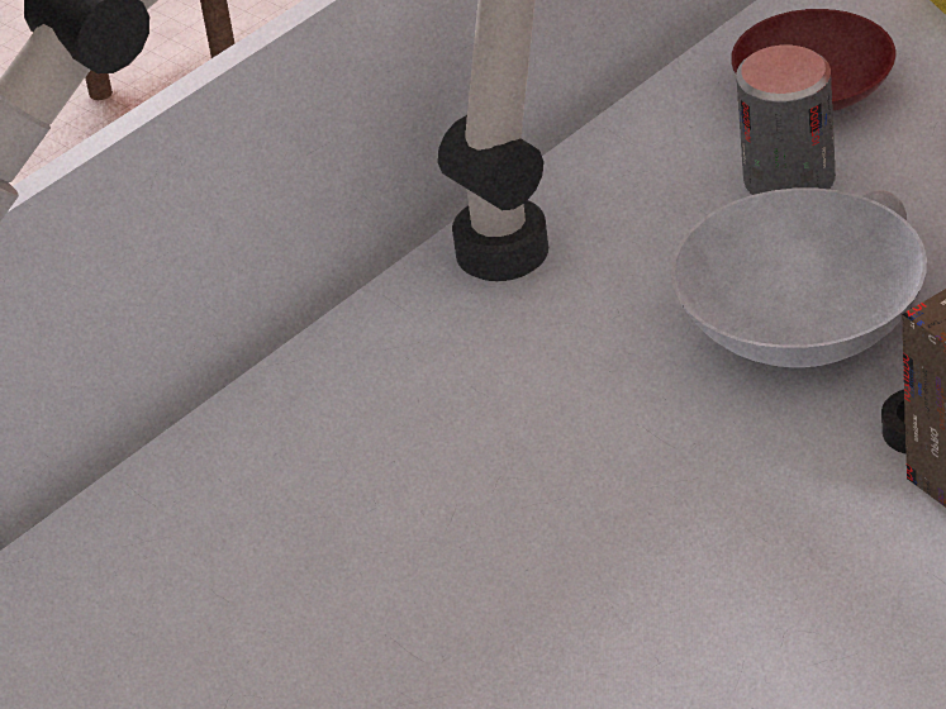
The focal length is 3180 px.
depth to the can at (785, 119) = 2.47 m
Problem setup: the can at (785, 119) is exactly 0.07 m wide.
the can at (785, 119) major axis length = 0.11 m
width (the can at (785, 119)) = 0.07 m
